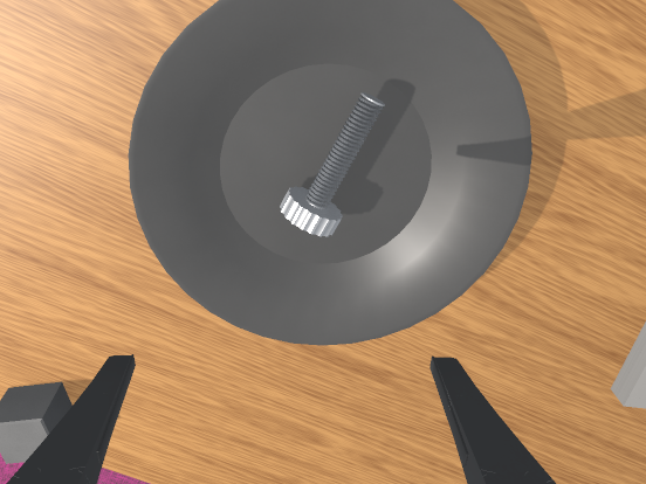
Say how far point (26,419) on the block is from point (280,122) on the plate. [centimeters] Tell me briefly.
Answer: roughly 22 cm
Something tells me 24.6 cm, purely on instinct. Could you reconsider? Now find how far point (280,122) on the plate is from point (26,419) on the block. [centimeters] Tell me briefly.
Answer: About 22 cm.
